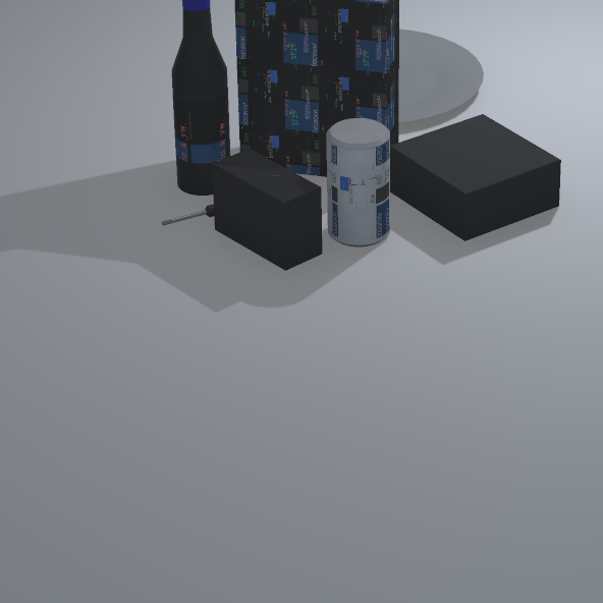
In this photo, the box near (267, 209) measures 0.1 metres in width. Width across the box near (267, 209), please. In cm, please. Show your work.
Real size = 10.0 cm (from the question)
Answer: 10.0 cm
